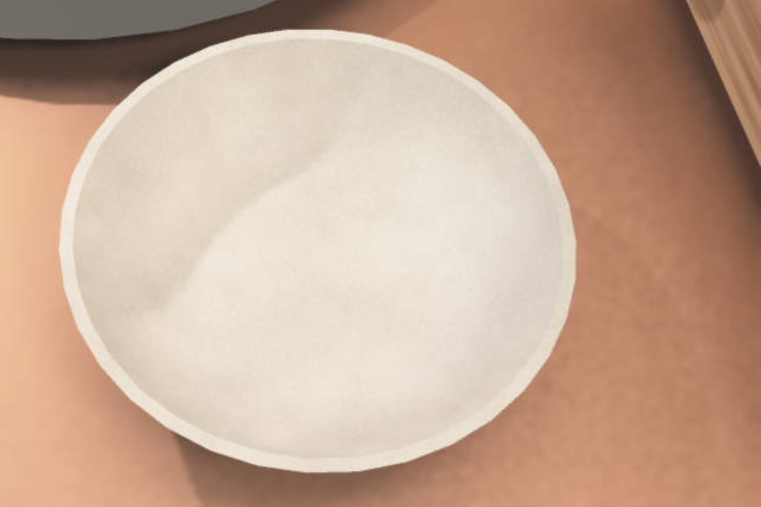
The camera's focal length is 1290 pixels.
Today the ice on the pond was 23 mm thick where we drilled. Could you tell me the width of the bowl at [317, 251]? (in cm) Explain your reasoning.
Depth: about 29.3 cm
Edge pixels: (60, 251), (575, 251)
Size in the image = 575 - 60 = 515 px
True size = depth * size in the image / focal length = 29.3 * 515 / 1290 = 11.7 cm
